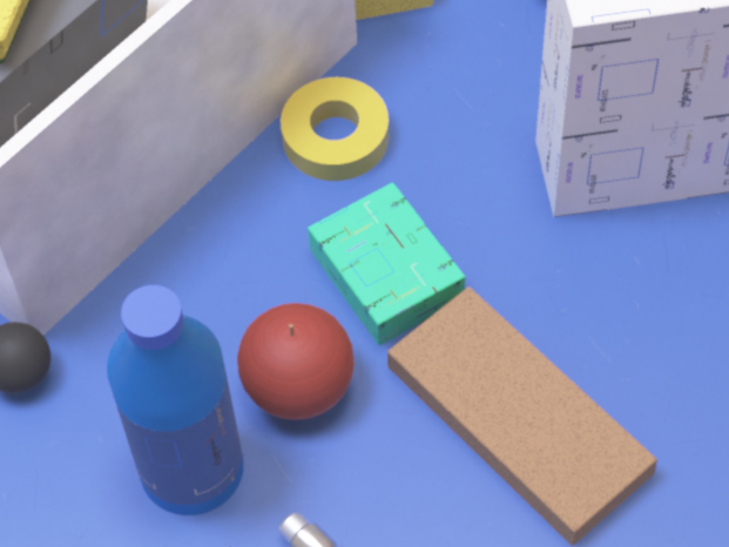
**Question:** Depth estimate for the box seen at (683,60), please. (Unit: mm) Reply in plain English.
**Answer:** Its depth is about 1032 millimetres.

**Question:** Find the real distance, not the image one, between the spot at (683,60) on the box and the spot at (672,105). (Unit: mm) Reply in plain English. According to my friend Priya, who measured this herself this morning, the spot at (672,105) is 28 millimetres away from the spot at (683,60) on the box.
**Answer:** 28 millimetres

